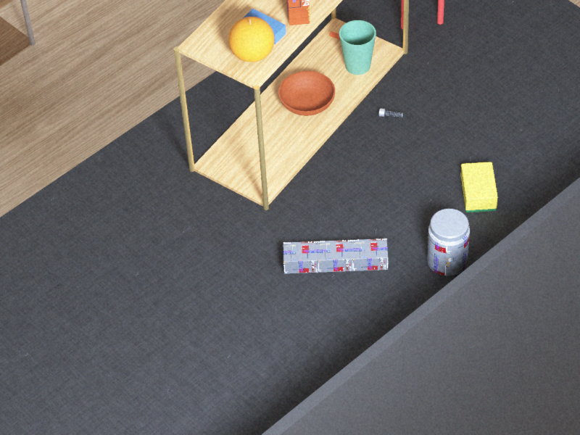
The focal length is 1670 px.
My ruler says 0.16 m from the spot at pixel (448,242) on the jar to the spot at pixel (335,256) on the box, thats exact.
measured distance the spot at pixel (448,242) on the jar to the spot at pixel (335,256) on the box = 0.16 m
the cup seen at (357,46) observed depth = 2.47 m
